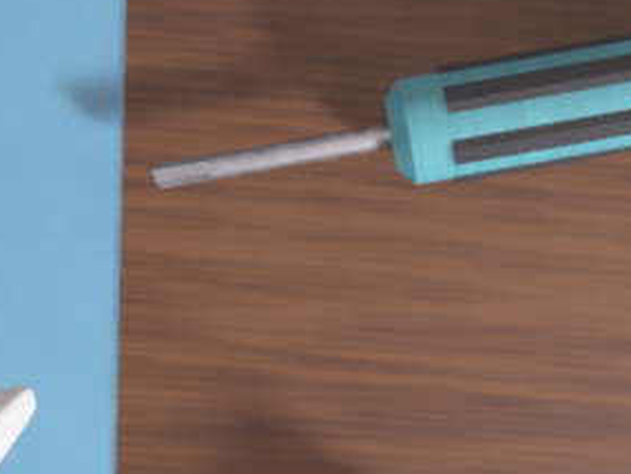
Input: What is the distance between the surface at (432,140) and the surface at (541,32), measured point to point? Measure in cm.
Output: 3.6
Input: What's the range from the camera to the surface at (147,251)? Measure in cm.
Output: 16.2
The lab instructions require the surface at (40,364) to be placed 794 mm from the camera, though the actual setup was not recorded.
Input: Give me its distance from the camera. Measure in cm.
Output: 16.5
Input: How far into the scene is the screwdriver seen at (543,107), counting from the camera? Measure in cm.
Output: 13.4
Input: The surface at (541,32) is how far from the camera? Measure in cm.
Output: 15.2
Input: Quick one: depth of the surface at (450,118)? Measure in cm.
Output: 13.5
